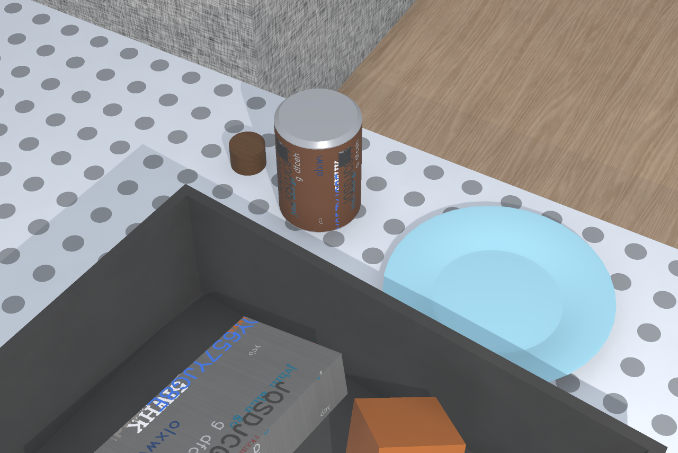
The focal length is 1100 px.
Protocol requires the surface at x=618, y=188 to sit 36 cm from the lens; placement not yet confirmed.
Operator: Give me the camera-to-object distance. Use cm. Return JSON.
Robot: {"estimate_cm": 186.1}
